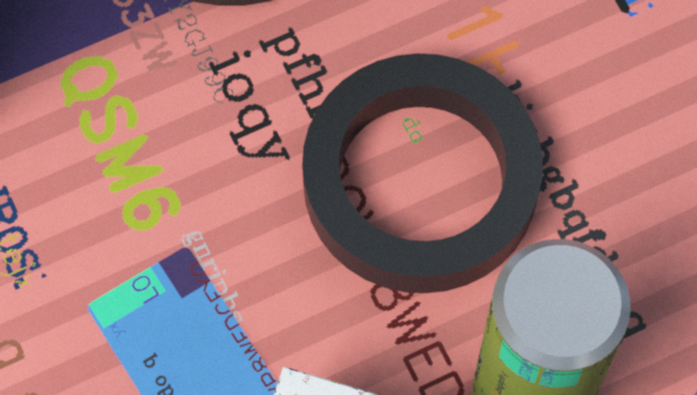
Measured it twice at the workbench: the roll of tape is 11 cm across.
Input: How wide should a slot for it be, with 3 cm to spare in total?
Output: 14 cm.
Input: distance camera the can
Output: 74.7 cm.
